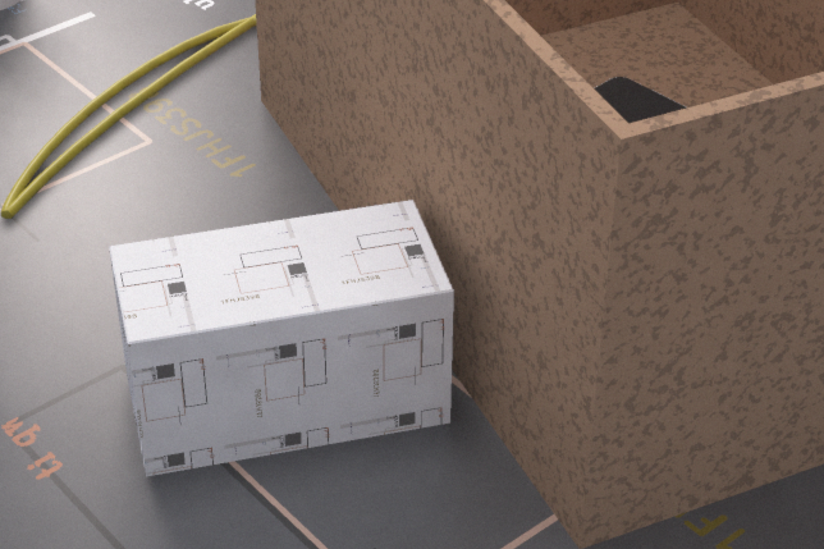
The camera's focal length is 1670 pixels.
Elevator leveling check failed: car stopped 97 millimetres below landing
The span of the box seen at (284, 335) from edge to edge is 149 millimetres.
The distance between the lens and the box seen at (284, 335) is 747 millimetres.
